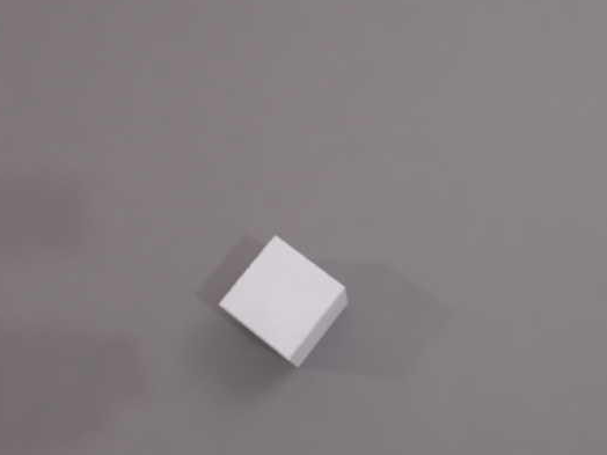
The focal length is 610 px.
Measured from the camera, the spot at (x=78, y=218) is 0.282 m away.
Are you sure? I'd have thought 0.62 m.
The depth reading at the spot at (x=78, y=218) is 0.282 m.
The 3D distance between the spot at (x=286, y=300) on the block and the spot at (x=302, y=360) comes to 0.038 m.
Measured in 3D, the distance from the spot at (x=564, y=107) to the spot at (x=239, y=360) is 0.184 m.
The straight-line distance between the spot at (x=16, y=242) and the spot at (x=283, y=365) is 0.136 m.
